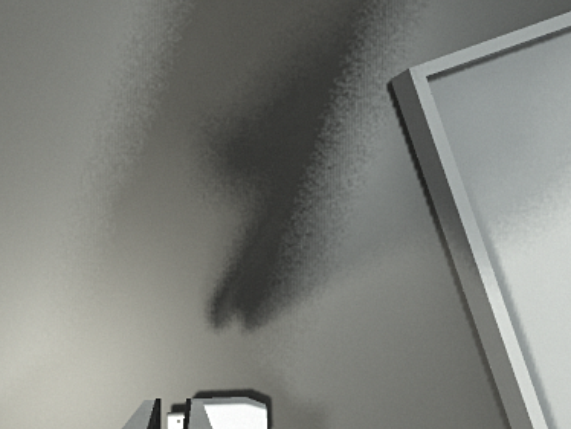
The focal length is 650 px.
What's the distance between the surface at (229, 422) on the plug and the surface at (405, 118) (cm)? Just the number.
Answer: 10.3
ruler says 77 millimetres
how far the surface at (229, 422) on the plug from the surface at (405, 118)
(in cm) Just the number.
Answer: 7.7
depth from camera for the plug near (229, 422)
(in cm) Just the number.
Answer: 14.4
